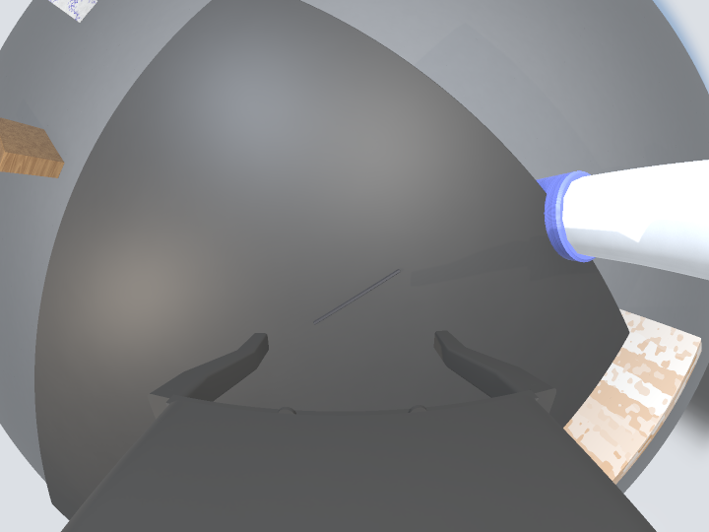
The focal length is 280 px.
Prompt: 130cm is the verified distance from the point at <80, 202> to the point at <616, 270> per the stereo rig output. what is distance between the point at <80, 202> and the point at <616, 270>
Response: 130cm

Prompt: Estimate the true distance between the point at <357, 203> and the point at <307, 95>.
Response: 7.3cm

